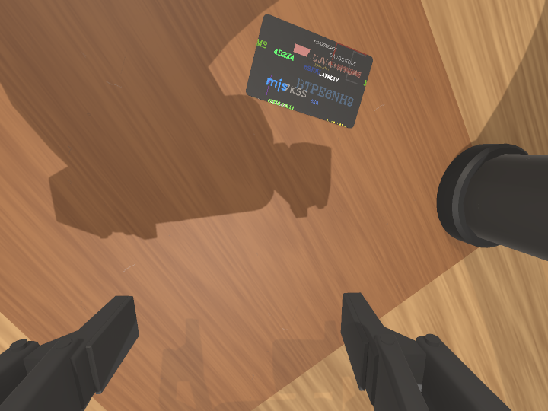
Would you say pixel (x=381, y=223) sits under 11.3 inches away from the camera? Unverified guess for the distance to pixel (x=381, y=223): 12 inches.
yes
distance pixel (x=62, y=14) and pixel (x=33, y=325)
From pixel (x=62, y=14) to pixel (x=33, y=325) it is 7.9 inches.
